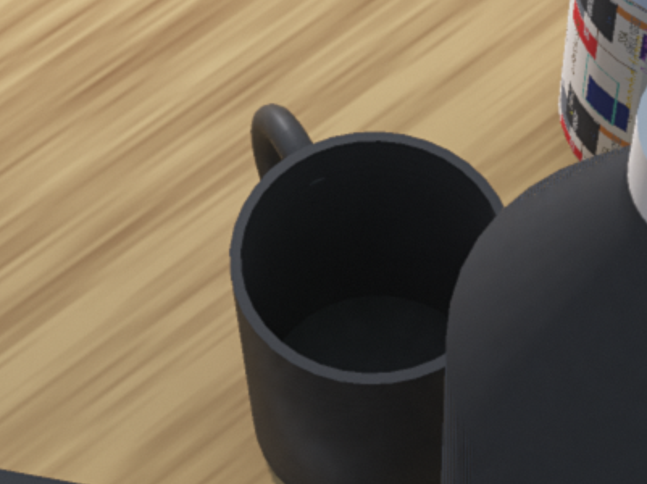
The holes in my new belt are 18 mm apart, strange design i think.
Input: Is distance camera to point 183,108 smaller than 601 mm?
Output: no
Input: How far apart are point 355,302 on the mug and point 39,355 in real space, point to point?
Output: 99 mm
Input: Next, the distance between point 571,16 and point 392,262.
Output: 92 mm
